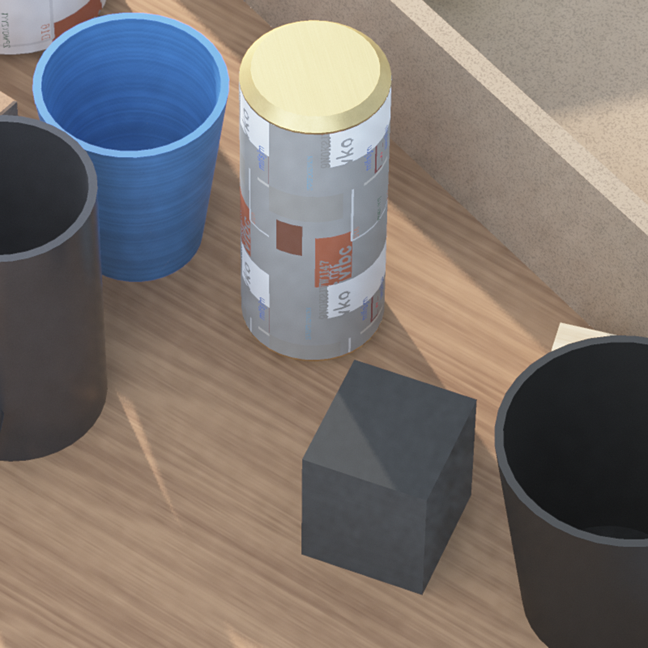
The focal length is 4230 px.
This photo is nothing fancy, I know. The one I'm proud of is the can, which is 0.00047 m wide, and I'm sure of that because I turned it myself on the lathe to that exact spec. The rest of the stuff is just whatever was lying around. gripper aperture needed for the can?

That 0.00047 m doesn't fit this picture. I'd estimate 0.05 m.

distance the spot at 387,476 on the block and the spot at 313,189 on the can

~0.11 m

